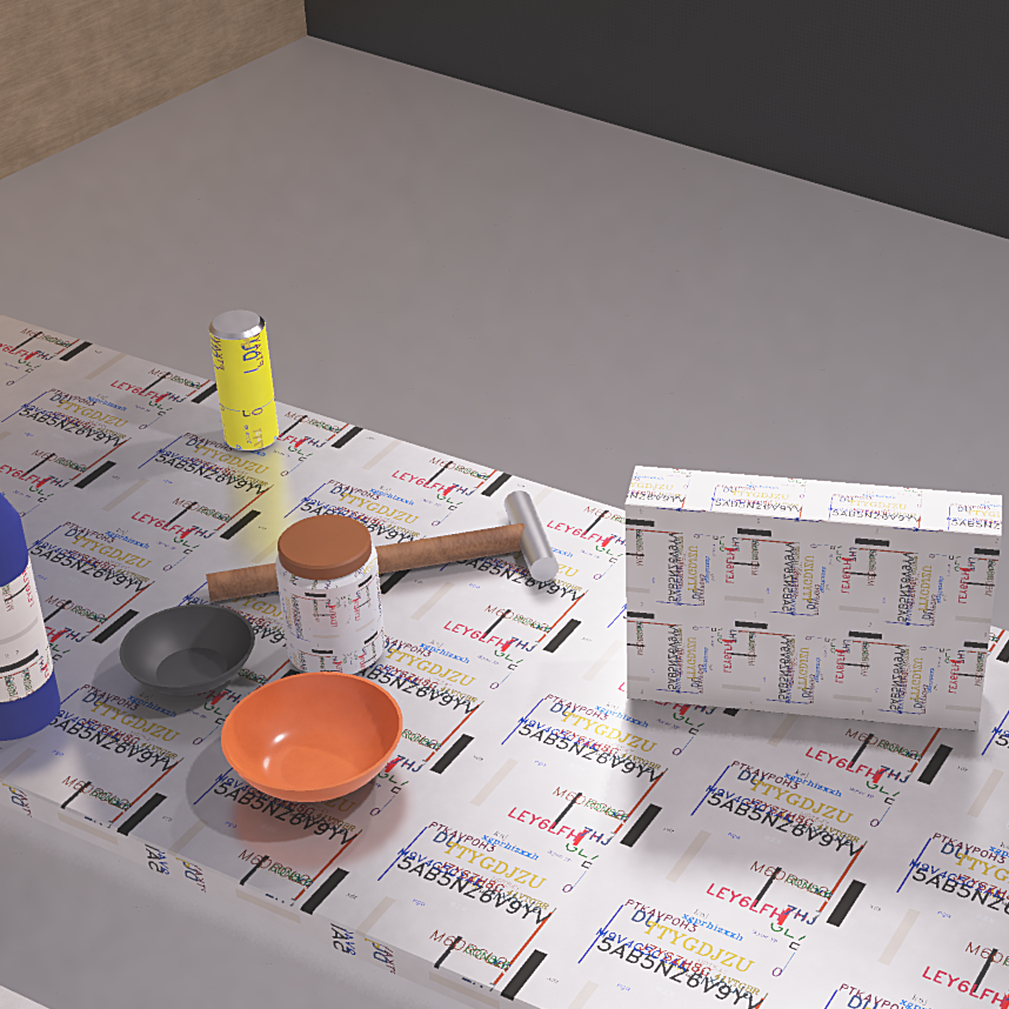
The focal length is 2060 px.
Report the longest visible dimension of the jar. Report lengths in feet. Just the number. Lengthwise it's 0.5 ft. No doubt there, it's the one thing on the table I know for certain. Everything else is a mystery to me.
0.5
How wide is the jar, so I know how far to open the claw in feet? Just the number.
0.3
